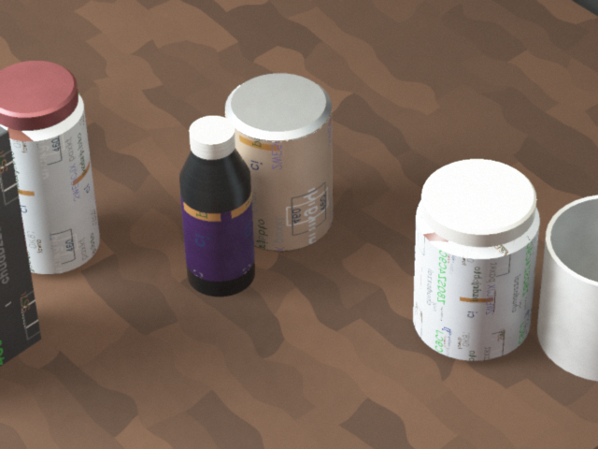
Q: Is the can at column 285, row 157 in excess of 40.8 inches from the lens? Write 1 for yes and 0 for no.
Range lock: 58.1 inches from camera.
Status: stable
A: 1
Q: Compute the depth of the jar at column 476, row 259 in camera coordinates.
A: 54 inches
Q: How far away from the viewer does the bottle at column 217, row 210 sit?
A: 57 inches
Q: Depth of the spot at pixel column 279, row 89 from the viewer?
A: 59.3 inches
